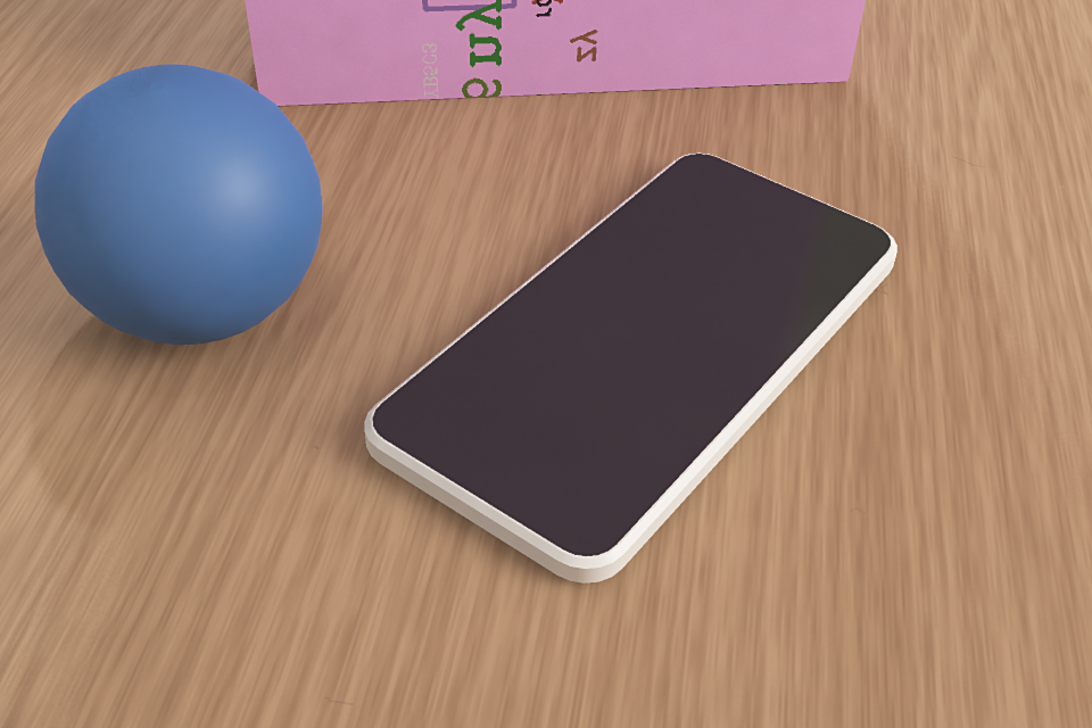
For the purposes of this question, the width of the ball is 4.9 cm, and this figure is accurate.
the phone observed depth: 24 cm
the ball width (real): 4.9 cm
